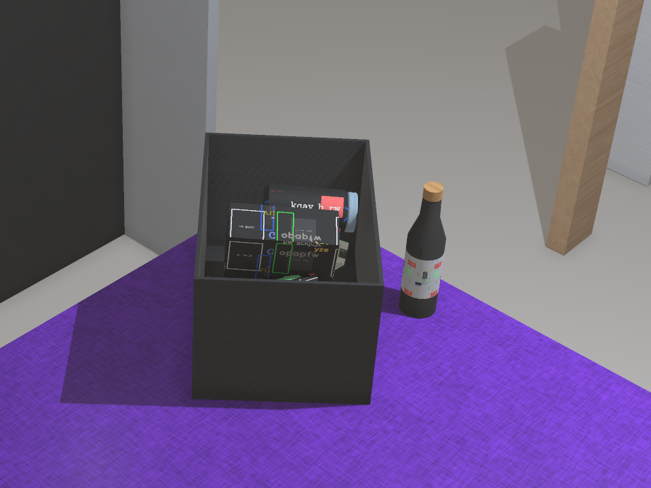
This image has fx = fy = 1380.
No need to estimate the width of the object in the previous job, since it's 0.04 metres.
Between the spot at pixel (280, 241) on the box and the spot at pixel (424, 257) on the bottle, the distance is 0.26 metres.
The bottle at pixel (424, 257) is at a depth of 2.13 metres.
